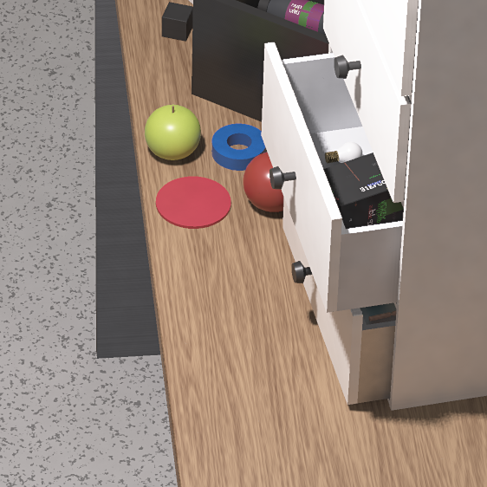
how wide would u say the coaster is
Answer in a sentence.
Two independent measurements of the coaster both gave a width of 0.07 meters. Width-wise, the coaster comes in at 0.07 meters.
